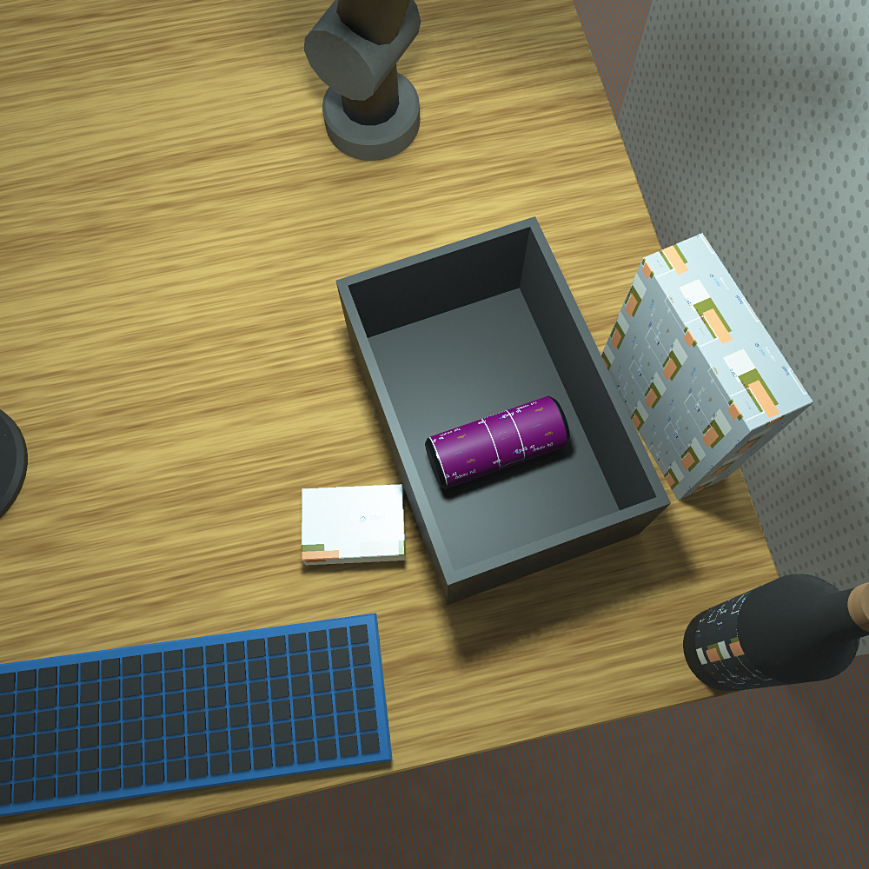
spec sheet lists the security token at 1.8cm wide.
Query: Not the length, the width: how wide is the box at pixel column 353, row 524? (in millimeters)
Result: 97 mm
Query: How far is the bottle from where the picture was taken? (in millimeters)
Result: 580 mm
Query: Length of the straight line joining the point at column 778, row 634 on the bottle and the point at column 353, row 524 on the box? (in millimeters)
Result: 384 mm
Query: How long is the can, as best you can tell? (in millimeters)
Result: 135 mm
